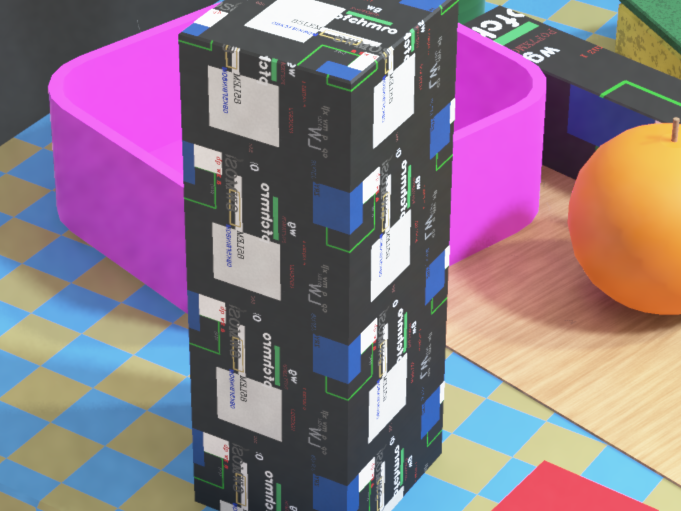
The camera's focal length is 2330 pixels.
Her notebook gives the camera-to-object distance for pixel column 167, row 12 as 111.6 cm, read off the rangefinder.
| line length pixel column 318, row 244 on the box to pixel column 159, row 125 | 24.3 cm |
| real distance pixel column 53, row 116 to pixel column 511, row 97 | 15.9 cm |
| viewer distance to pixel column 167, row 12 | 111.6 cm |
